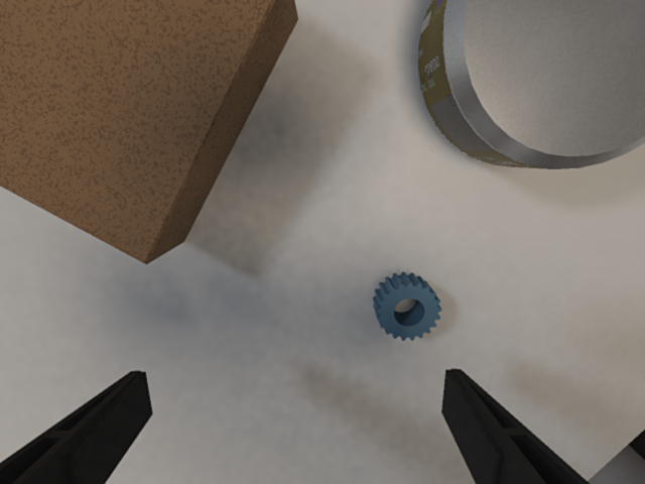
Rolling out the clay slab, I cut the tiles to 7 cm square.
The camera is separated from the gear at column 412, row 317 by 14 cm.
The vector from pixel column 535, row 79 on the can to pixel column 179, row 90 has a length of 11 cm.
